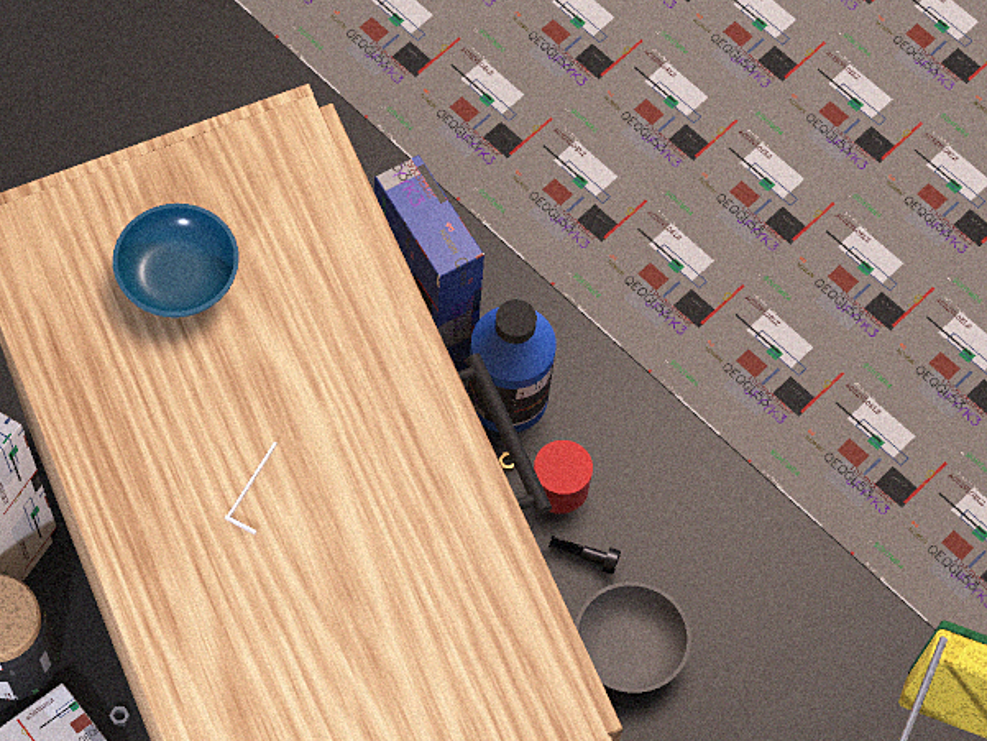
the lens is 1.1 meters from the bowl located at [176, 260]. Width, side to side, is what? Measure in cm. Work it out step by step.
Distance from the camera = 110.0 cm (as stated)
Opposite edges: (112, 260), (237, 260)
Span in the image = 237 - 112 = 125 px
Focal length ~ 2420 px
True span = distance from the camera * span in the image / focal length = 110.0 * 125 / 2420 = 5.7 cm
